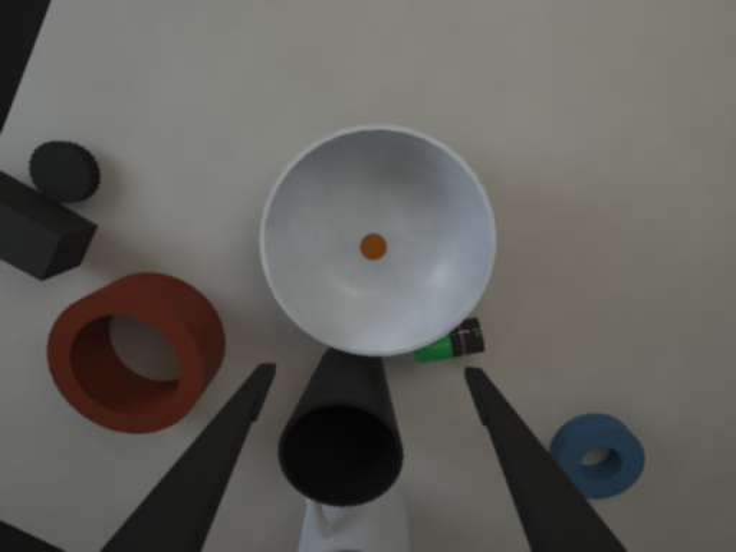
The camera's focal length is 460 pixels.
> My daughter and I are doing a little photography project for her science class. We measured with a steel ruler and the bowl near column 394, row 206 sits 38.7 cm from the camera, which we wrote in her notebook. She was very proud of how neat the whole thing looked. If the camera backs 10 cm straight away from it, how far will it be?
That comes to 48.7 cm.
